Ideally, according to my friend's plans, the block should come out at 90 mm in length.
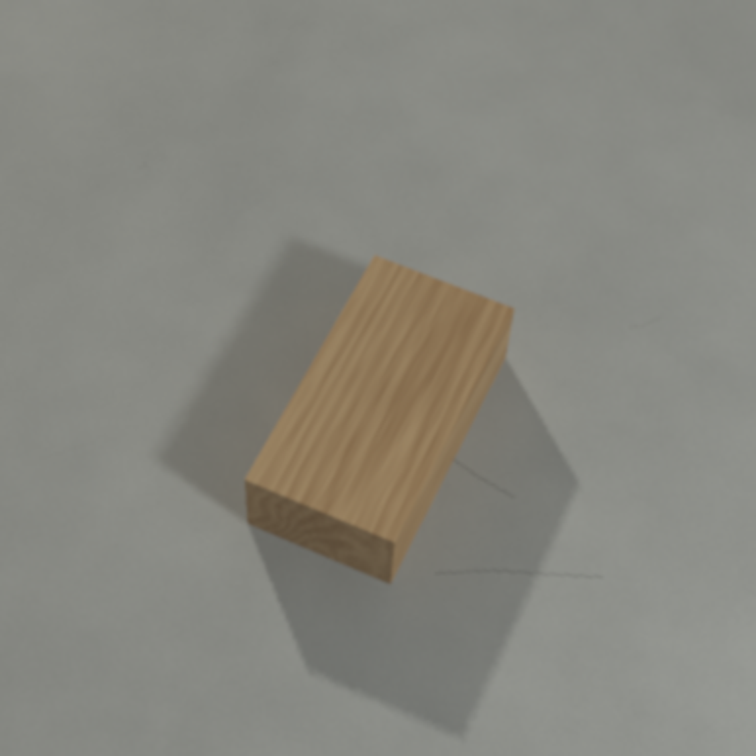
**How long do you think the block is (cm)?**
about 6.8 centimeters

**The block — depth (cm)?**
about 35.9 centimeters

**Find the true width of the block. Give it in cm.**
about 3.7 centimeters

